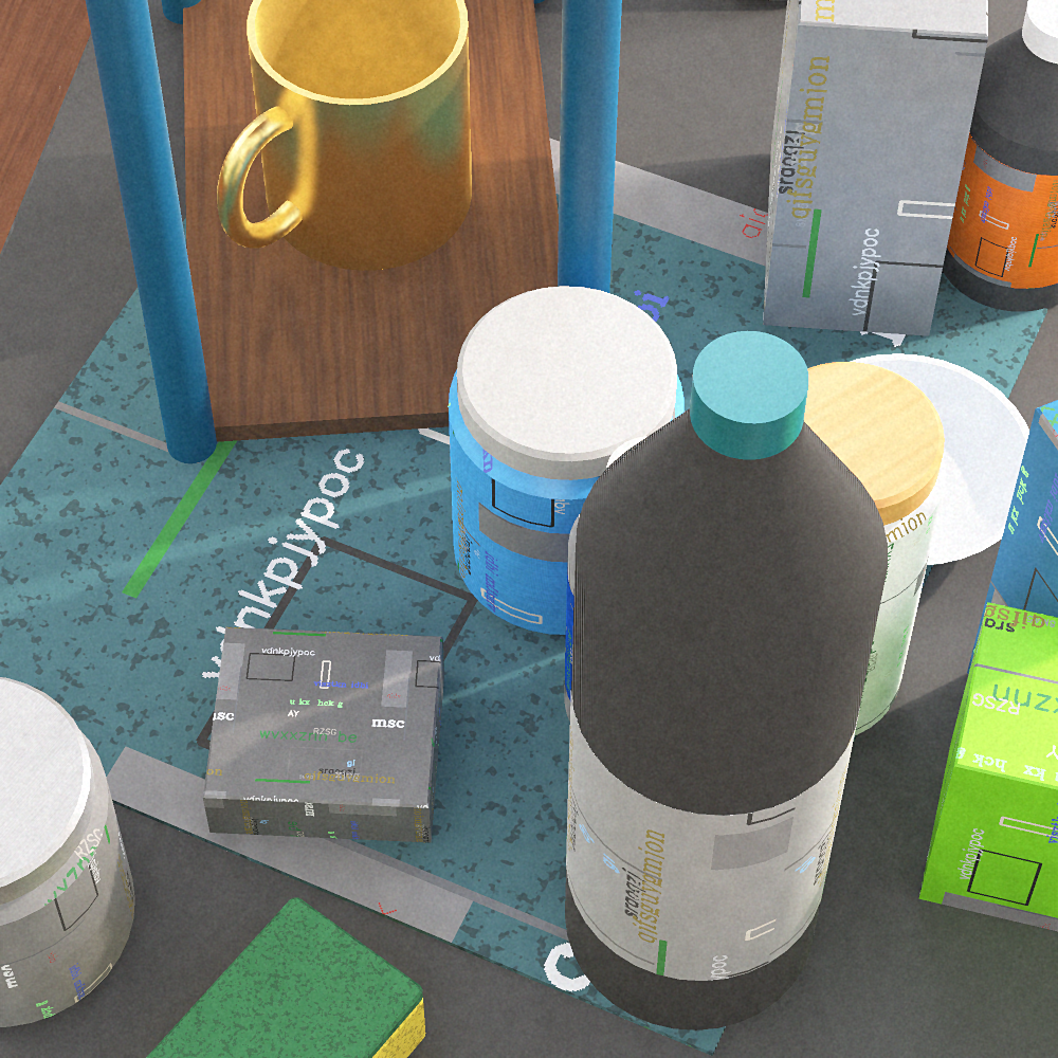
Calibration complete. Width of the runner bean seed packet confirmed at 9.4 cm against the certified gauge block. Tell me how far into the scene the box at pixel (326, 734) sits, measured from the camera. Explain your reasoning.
Real size: about 8.1 cm
Edges: (211, 729), (438, 739)
Size in the image = sqrt((438 - 211)^2 + (739 - 729)^2) = 227 px
Focal length: about 2740 px
Distance = focal length * real size / size in the image = 2740 * 8.1 / 227 = 97.8 cm
